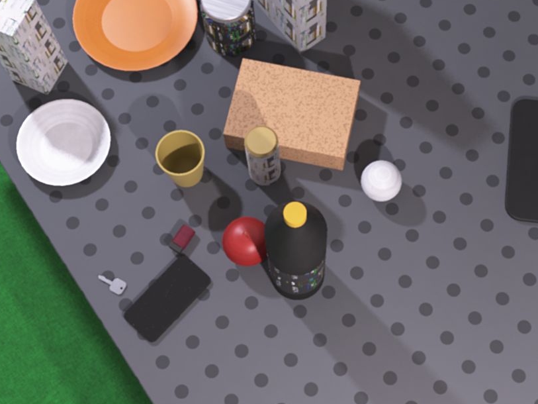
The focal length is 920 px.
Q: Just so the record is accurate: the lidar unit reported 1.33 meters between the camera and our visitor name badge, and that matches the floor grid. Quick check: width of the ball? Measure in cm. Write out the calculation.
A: Distance ≈ 149.2 cm
Opposite edges: (367, 166), (395, 194)
Apparent size = √((395 − 367)² + (194 − 166)²) = 40 px
Physical size = distance × apparent size ÷ focal length = 149.2 × 40 ÷ 920 = 6.5 cm
